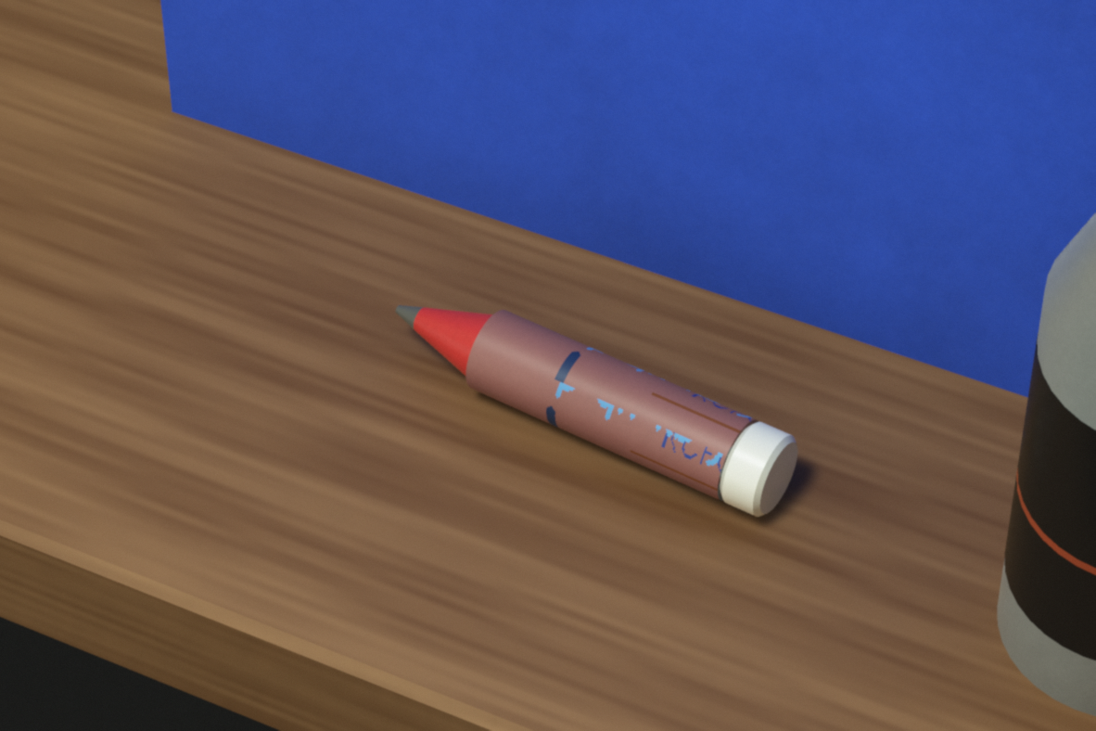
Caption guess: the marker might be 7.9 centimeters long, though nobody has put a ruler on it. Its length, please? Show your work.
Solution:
Distance ≈ 65.9 cm
Edges: (396, 308), (788, 482)
Apparent span = √((788 - 396)² + (482 - 308)²) = 429 px
Focal length ≈ 3430 px
True span = distance × apparent span / focal length = 65.9 × 429 / 3430 = 8.2 cm
